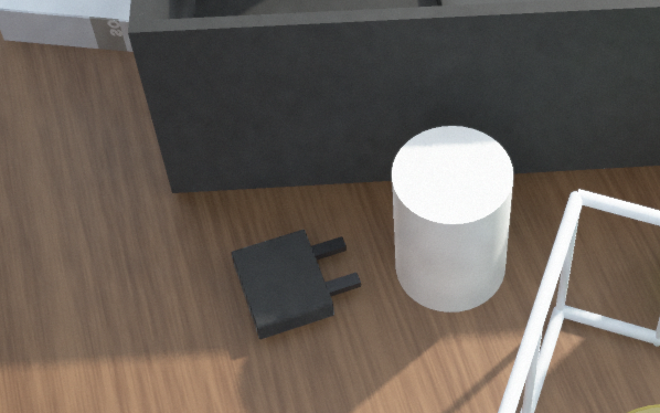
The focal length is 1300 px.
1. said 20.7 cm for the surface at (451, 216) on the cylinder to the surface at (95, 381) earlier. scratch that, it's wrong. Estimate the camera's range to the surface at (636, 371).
59.6 cm
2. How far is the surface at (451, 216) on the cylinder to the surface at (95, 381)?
18.4 cm
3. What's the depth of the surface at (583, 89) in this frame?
60.8 cm
